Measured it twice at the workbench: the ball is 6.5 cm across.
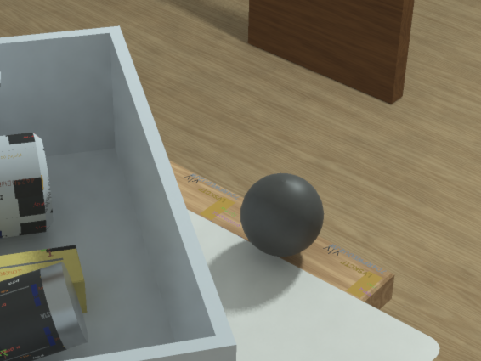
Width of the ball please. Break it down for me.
True size = 6.5 cm, as given
There's nothing to calculate: the width is 6.5 cm.
